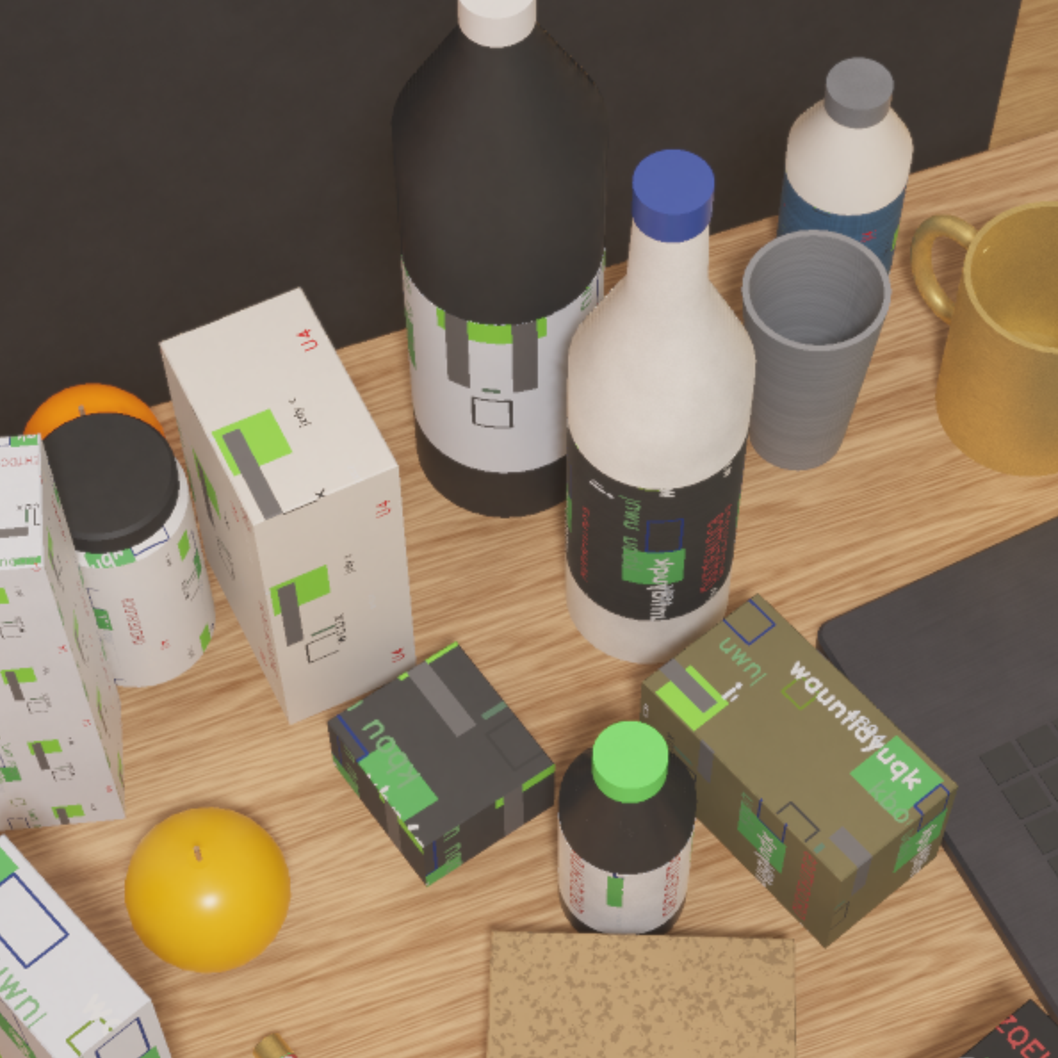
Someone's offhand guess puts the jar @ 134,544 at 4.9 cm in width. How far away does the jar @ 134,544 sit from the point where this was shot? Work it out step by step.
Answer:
Actual span ≈ 5.5 cm
Endpoints: (78, 562), (196, 526)
Span in the image = √((196 - 78)² + (562 - 526)²) = 123 px
Focal length ≈ 2710 px
Depth = focal length · actual span / span in the image = 2710 · 5.5 / 123 = 121.2 cm
